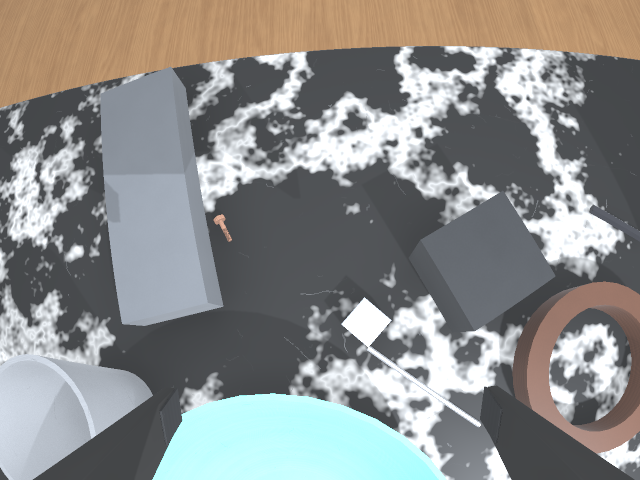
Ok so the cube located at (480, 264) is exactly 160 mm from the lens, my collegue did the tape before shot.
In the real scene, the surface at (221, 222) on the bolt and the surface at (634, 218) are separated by 219 mm, point to point.
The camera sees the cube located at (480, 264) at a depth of 160 mm.
